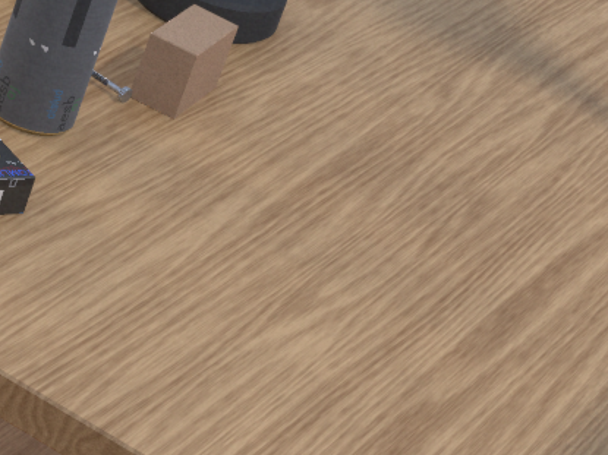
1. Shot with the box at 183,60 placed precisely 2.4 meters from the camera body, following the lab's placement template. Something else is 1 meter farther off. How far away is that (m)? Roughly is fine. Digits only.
3.4
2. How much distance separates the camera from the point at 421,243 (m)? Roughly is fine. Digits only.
2.4
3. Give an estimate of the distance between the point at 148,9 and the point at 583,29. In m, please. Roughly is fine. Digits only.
0.5
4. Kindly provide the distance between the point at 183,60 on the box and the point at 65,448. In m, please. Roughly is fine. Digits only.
0.5
